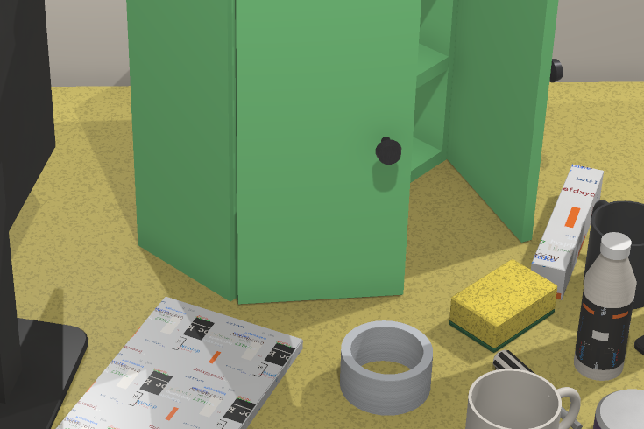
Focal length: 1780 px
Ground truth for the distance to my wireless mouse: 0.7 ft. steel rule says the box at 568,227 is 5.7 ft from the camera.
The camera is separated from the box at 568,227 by 5.7 ft.
